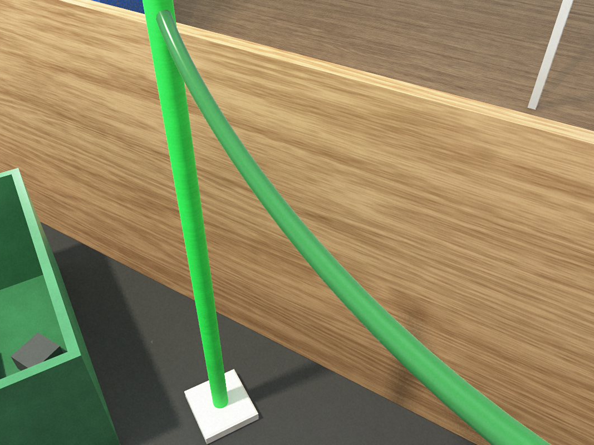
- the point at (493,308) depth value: 610 mm
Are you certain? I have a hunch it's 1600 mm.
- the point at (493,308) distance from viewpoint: 610 mm
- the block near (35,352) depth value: 622 mm
